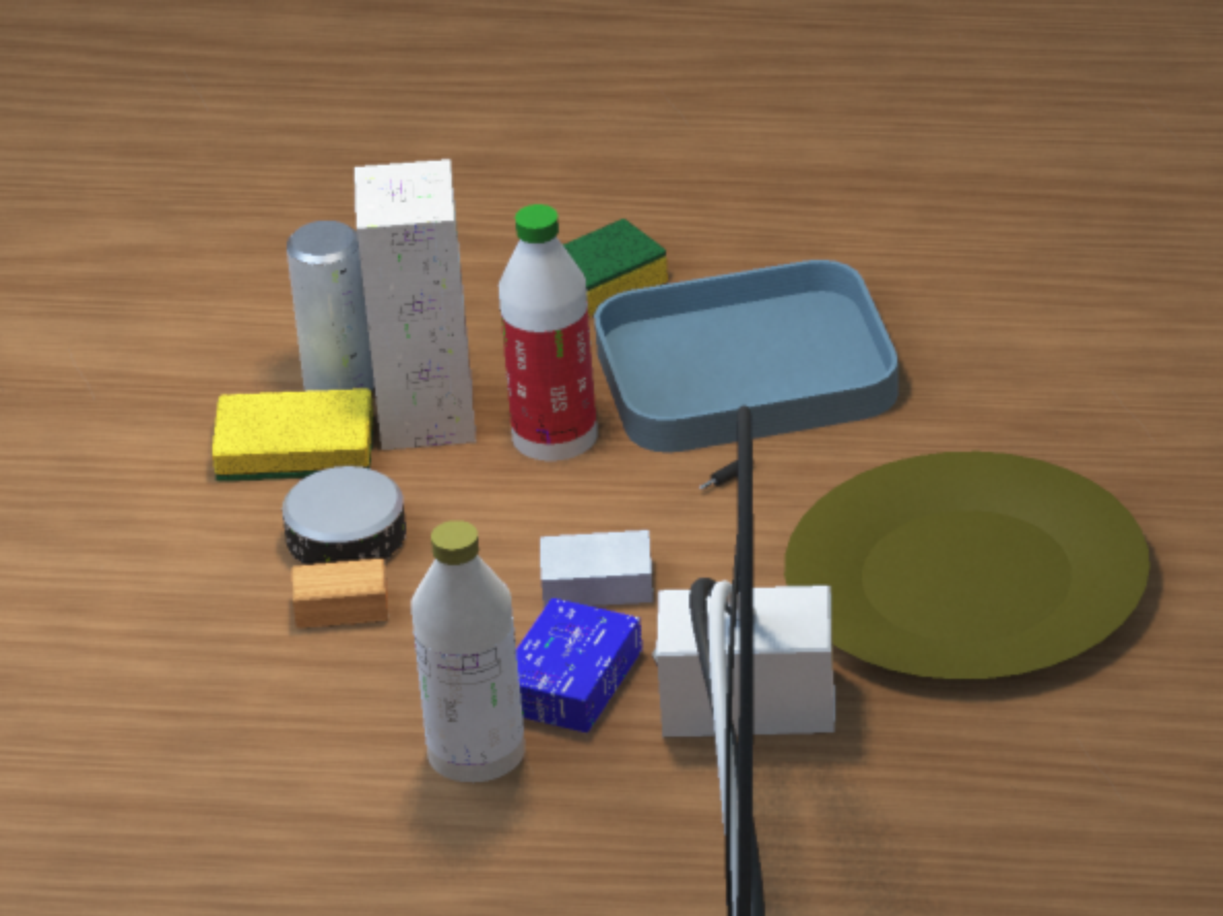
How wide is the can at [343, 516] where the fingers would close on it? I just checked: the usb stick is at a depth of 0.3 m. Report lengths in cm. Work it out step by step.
Distance from the camera: about 321.6 cm
Endpoints: (283, 518), (402, 511)
Size in pixels = sqrt((402 - 283)^2 + (518 - 511)^2) = 119 px
Focal length: about 4610 px
Physical size = distance from the camera * size in pixels / focal length = 321.6 * 119 / 4610 = 8.3 cm
